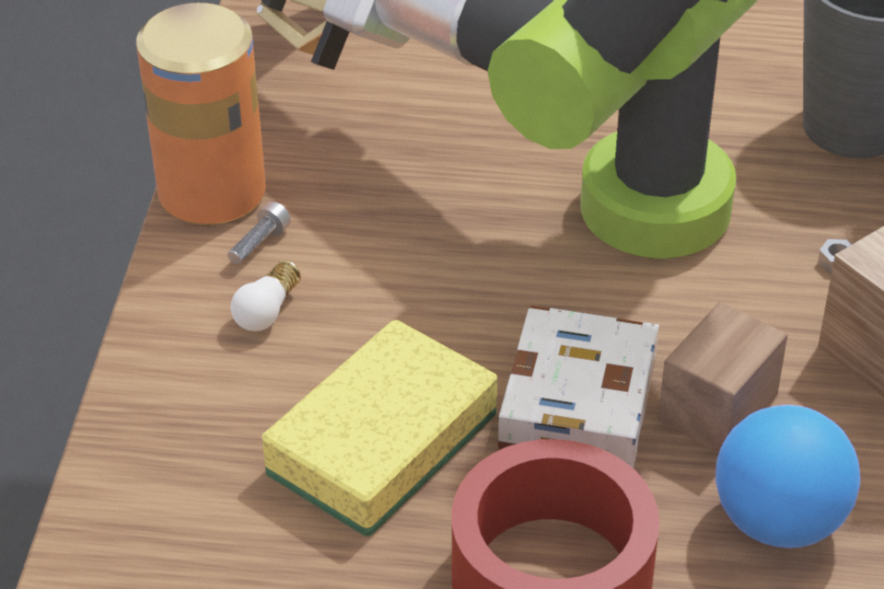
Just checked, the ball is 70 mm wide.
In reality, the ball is 70 mm wide.
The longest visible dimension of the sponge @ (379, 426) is 114 mm.
